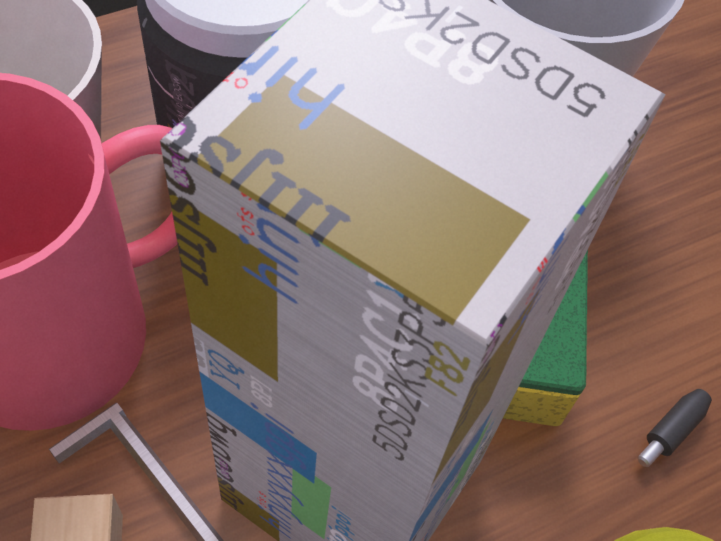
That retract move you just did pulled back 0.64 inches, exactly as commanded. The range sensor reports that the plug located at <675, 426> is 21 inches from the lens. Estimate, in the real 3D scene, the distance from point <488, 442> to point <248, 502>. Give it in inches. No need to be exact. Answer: 5 inches
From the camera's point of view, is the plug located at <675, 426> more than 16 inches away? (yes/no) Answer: yes
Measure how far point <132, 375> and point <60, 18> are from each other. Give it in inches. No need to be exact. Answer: 8 inches
